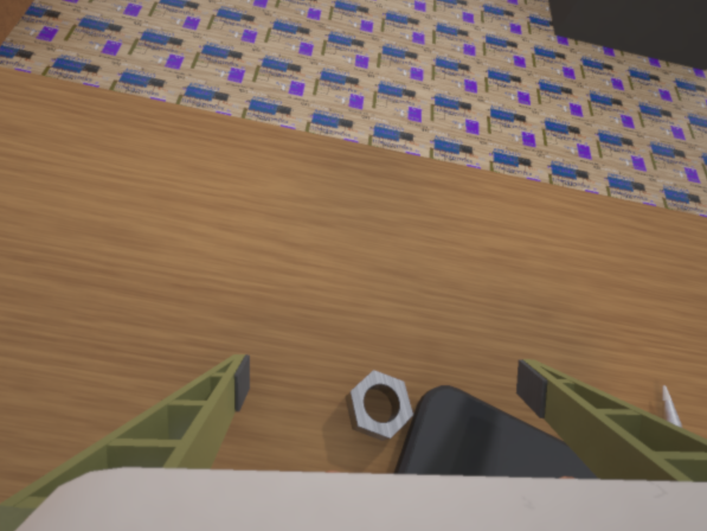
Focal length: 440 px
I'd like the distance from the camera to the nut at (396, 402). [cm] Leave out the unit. 15.5
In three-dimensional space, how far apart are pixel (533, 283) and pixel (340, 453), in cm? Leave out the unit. 11
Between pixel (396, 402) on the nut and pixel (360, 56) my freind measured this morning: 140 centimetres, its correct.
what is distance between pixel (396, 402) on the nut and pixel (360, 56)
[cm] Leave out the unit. 140
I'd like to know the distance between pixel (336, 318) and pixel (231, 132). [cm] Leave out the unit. 9.8
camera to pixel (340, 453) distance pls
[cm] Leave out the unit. 14.6
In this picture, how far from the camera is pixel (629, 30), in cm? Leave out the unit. 159.3
